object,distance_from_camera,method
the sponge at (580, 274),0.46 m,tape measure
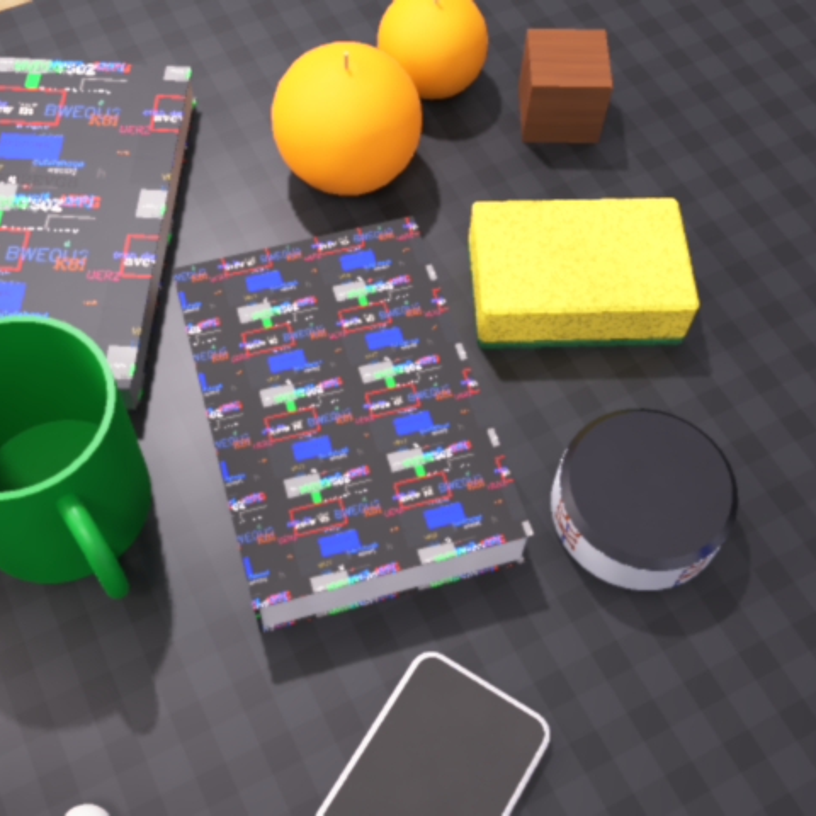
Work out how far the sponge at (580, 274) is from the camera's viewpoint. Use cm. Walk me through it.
Distance from the camera ≈ 46.0 cm (your figure)
So the depth is 46.0 cm.
